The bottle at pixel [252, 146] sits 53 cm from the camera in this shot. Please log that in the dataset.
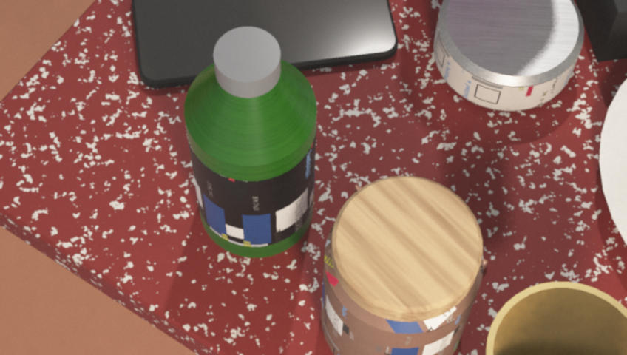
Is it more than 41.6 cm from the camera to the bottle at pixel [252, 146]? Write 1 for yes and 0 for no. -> 1
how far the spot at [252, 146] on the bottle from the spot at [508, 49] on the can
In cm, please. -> 19.7
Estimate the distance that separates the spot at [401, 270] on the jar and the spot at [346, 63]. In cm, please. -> 20.4
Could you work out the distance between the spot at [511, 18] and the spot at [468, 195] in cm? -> 10.8
